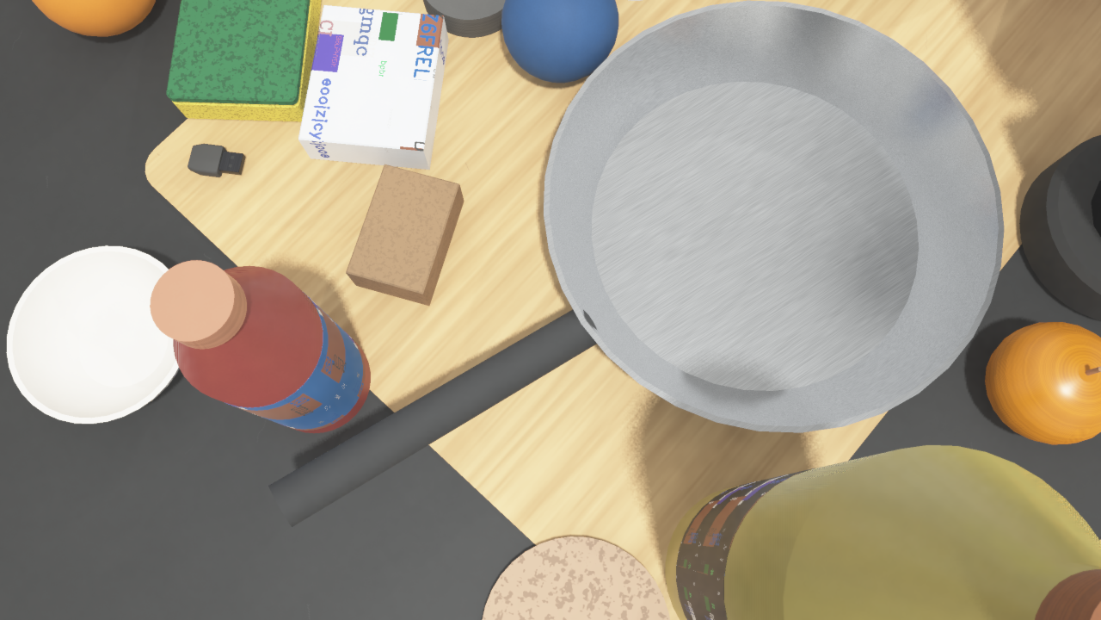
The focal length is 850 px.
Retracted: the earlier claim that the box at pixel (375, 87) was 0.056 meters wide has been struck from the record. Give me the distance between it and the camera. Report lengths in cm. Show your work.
Physical size ≈ 7.4 cm
Edge pixels: (310, 77), (440, 96)
Apparent size = √((440 - 310)² + (96 - 77)²) = 131 px
Distance from the camera = focal length · physical size / apparent size = 850 · 7.4 / 131 = 48.0 cm
